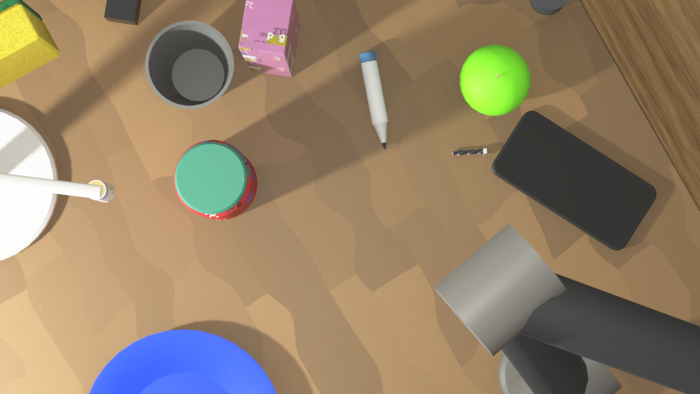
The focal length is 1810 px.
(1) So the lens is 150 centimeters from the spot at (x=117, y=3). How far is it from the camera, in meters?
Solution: 1.5 m
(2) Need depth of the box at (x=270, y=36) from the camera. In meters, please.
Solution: 1.36 m
